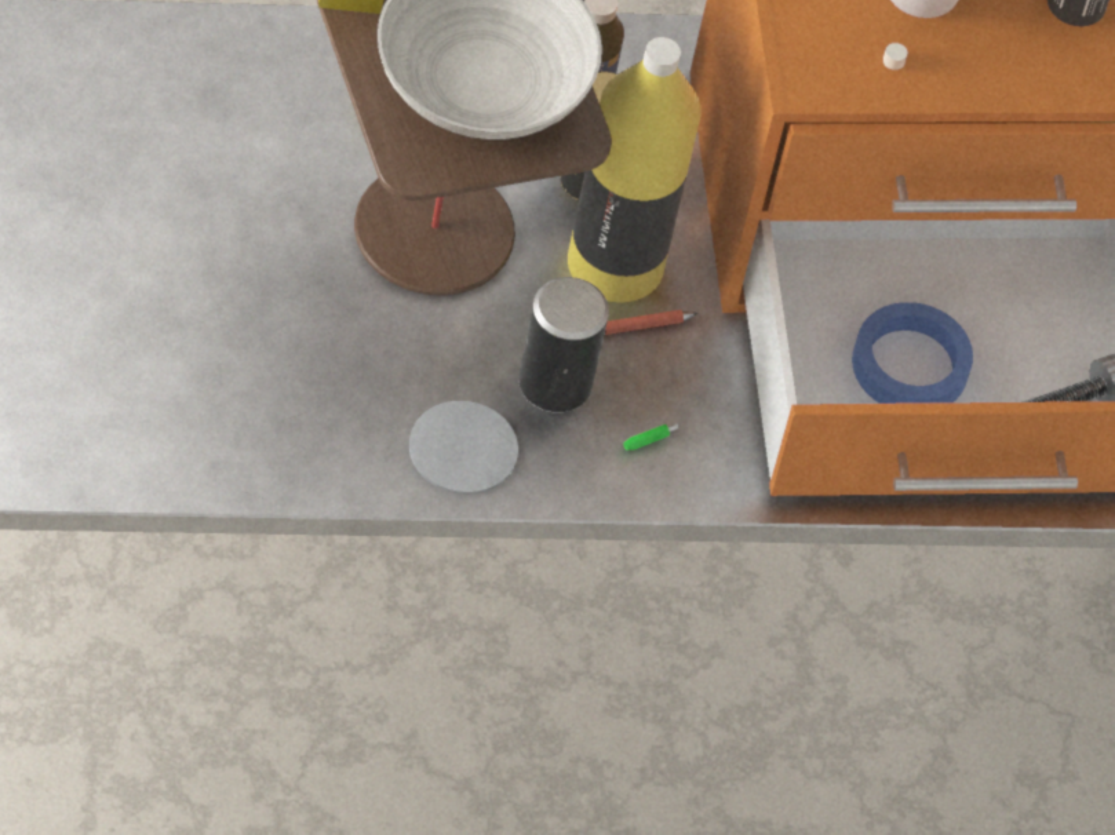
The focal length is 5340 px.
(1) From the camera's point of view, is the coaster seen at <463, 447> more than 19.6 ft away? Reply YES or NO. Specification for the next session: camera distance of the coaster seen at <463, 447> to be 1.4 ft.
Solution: NO
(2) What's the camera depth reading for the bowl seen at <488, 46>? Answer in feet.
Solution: About 15.2 ft
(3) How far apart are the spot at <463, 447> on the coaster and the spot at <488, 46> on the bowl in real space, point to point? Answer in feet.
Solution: About 1.2 ft
